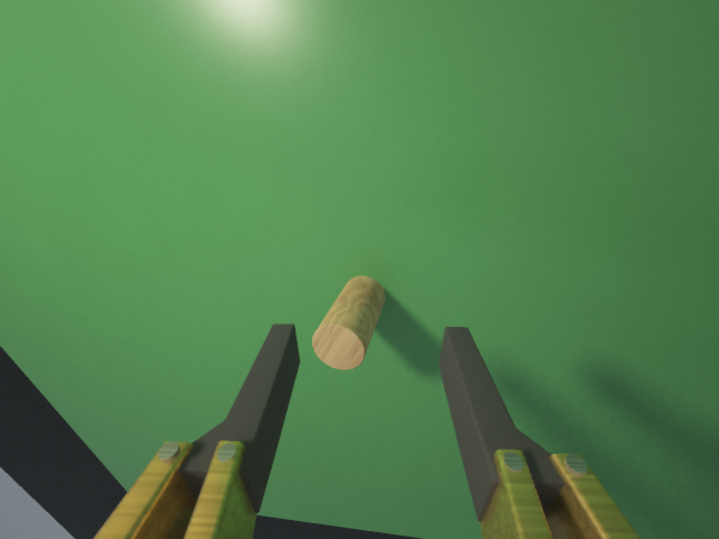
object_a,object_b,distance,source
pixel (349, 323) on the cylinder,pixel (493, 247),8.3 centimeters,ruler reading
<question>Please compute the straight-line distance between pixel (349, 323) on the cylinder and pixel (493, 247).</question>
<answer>8.3 centimeters</answer>
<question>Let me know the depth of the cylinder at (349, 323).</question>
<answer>13.7 centimeters</answer>
